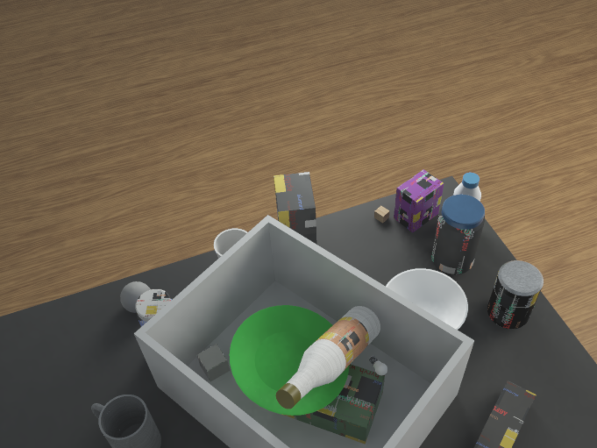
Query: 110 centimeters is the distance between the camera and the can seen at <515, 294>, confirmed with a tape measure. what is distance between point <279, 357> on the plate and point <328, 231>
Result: 36.7 centimeters.
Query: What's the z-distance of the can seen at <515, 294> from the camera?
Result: 110 centimeters.
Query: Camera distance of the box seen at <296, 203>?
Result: 119.3 centimeters.
